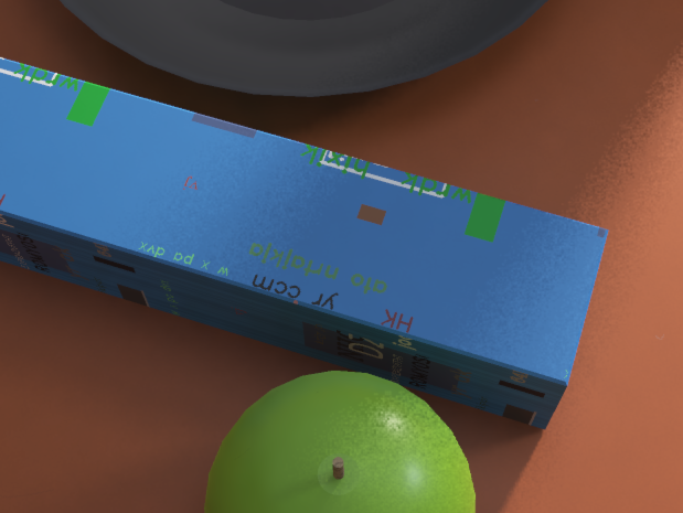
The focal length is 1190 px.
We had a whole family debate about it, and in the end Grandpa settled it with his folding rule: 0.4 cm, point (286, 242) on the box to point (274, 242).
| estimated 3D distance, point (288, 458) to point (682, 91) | 23.7 cm. |
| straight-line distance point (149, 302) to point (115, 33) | 10.4 cm. |
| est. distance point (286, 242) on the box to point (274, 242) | 0.4 cm. |
